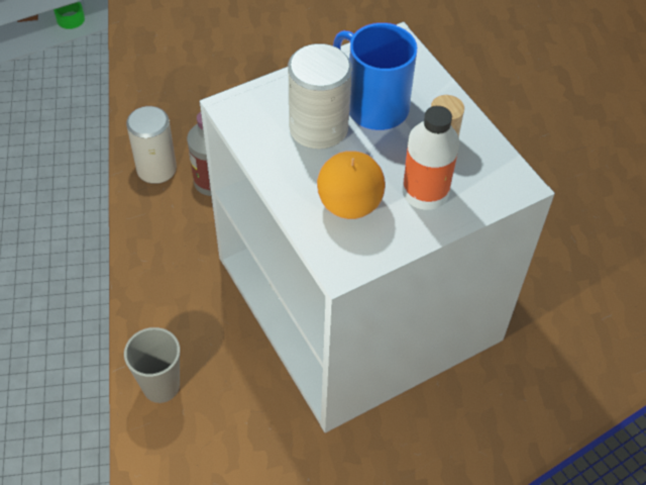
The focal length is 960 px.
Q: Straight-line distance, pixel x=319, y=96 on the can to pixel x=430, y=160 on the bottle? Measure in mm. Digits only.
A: 150
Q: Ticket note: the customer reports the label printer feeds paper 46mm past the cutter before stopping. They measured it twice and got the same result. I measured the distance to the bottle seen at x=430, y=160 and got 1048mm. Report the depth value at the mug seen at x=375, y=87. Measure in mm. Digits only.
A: 1130
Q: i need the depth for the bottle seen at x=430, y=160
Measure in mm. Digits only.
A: 1048
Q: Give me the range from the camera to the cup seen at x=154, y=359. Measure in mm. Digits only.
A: 1362
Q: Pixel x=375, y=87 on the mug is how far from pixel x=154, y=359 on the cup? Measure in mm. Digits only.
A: 516
